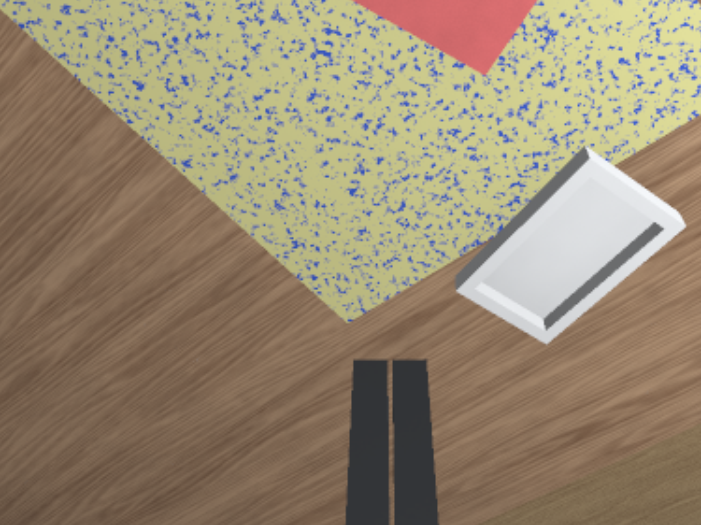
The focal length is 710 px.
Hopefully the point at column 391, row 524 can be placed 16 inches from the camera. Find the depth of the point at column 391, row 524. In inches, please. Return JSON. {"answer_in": 22.1}
